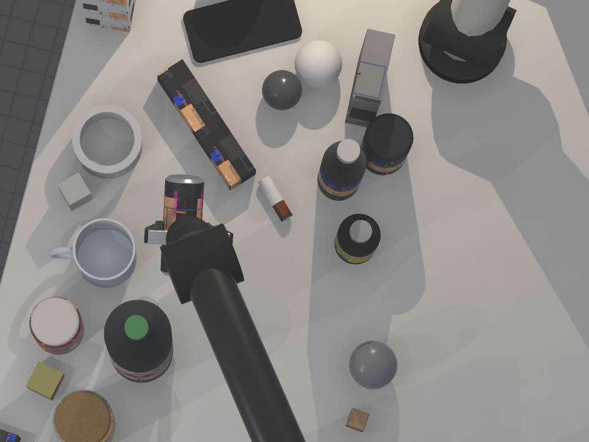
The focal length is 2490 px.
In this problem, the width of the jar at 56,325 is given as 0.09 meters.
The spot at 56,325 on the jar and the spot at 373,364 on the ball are 0.56 meters apart.
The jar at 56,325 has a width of 0.09 meters.
